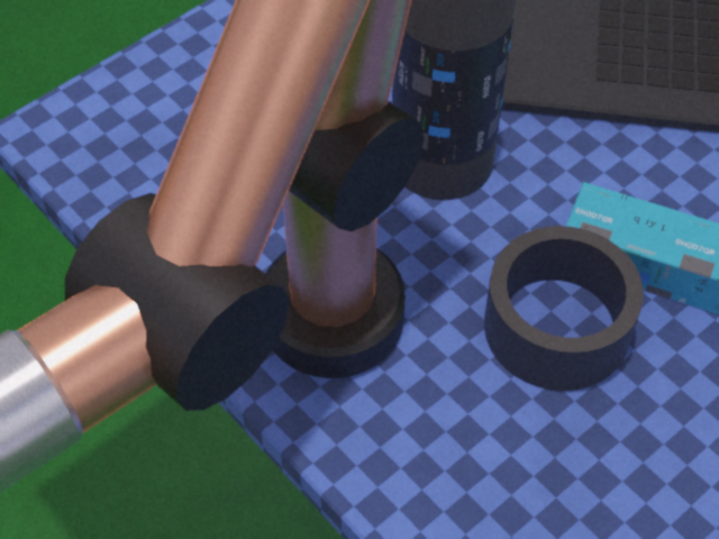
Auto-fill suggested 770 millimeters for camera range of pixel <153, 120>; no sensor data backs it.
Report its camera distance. ~952 millimeters
